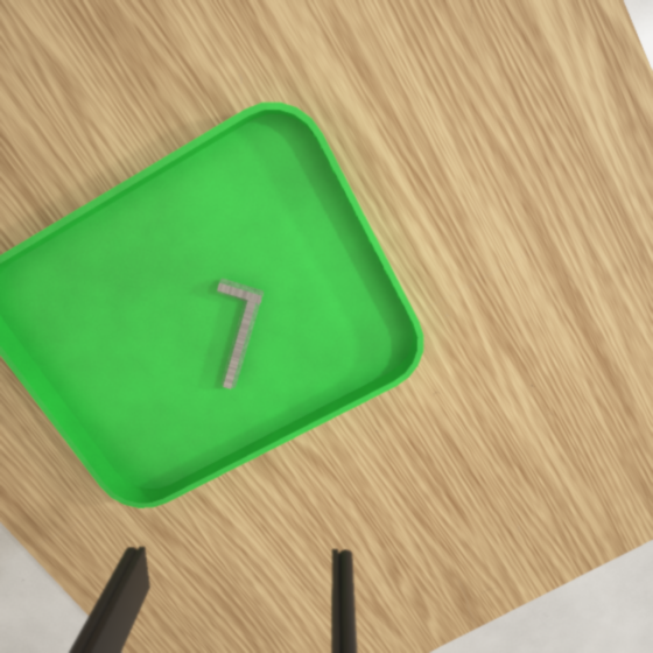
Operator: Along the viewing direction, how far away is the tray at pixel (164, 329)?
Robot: 23.7cm
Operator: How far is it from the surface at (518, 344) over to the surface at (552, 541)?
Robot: 11.6cm
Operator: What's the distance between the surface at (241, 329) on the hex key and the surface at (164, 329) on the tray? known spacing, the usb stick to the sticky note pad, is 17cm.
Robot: 3.8cm
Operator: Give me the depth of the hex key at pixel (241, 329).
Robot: 23.1cm
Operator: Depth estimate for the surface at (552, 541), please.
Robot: 27.4cm
